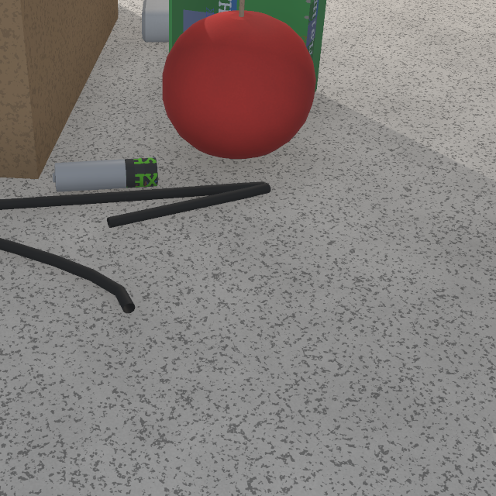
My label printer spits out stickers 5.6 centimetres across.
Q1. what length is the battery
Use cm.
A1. 5.1 centimetres

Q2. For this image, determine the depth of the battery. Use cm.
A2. 39.1 centimetres

